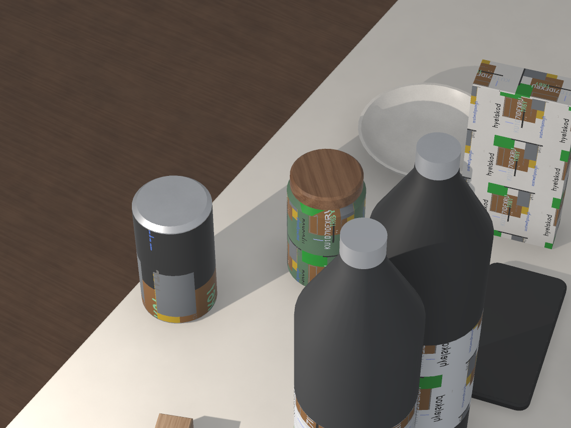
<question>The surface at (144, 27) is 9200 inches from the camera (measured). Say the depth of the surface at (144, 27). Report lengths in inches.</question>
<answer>I think there's been a mix-up: it looks like 118.6 inches, not 9200 inches.</answer>
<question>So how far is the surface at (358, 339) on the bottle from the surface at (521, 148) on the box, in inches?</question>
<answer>14.8 inches</answer>
